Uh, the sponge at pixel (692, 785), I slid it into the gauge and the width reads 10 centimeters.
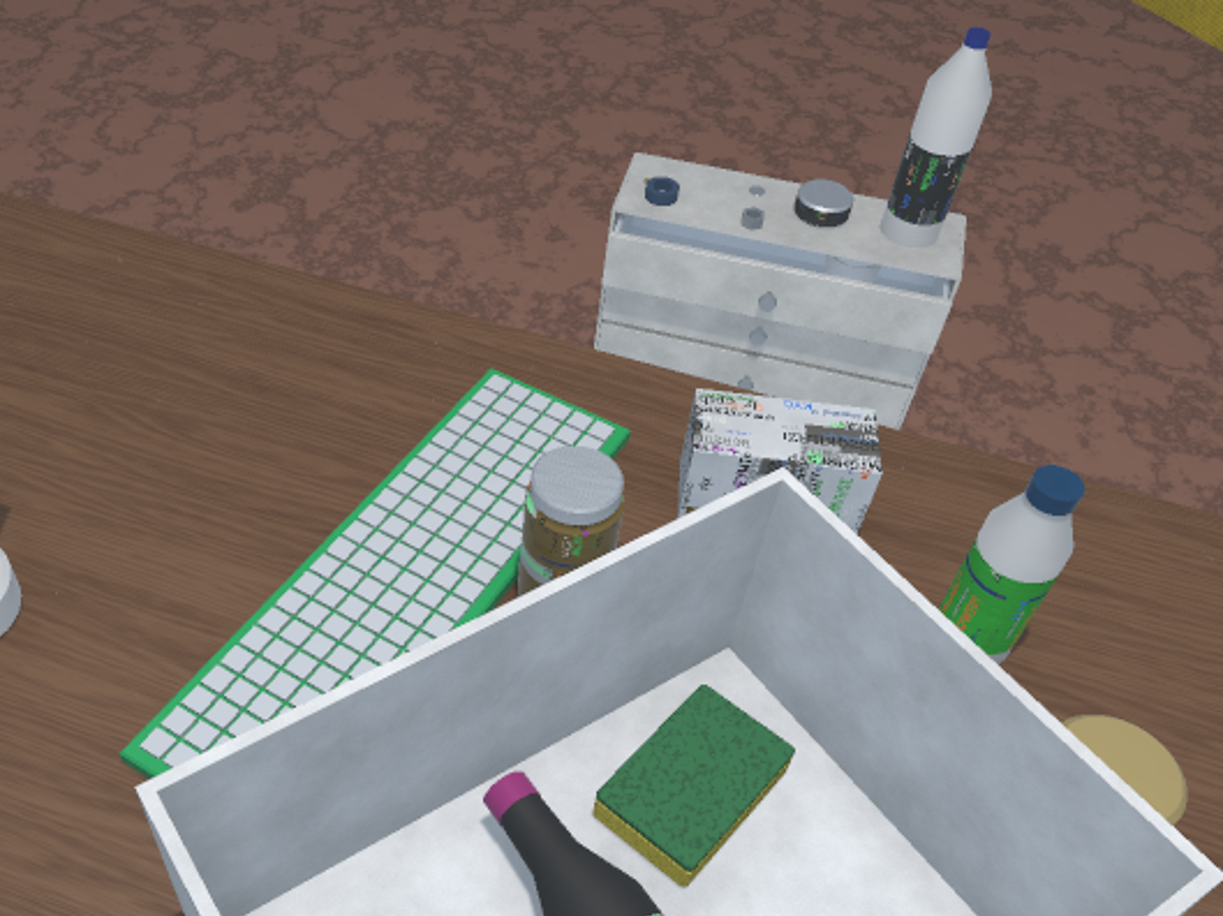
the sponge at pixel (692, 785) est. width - 10 centimeters
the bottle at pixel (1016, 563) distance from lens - 99 centimeters
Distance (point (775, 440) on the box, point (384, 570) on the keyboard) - 38.6 centimeters
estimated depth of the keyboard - 111.9 centimeters
